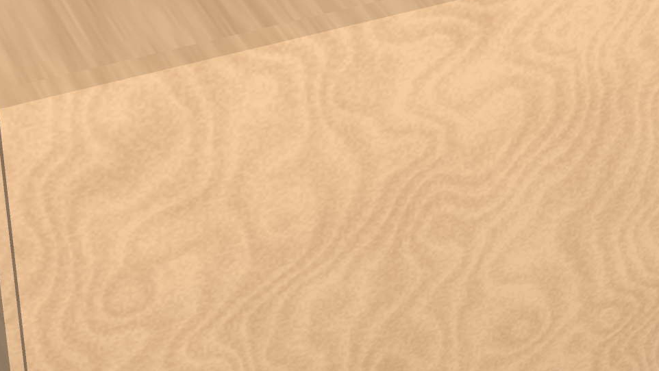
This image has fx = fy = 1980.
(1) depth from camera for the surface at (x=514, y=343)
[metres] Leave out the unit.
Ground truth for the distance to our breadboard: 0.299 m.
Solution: 0.555
